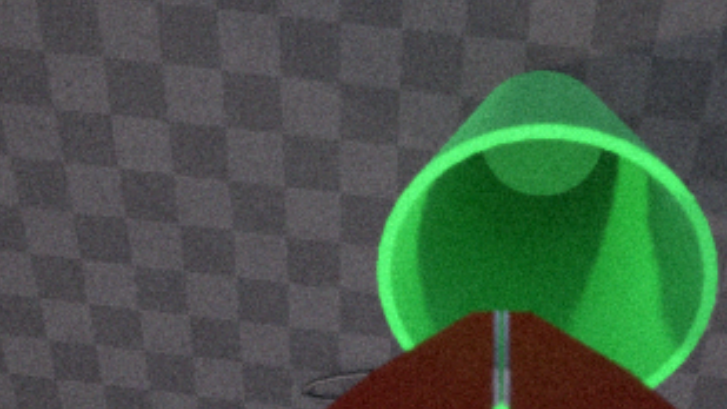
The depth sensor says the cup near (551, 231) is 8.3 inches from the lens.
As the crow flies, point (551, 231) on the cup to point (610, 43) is 3 inches.
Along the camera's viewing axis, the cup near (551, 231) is 8.3 inches out.
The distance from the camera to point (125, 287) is 12.5 inches.
